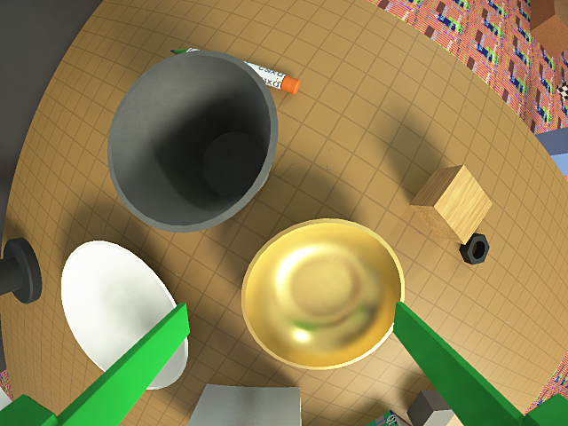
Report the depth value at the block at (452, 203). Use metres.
Approximately 0.155 m.
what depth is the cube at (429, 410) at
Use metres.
Maybe 0.177 m.
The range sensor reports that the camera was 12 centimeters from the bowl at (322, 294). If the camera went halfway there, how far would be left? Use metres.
That would be 0.06 m.
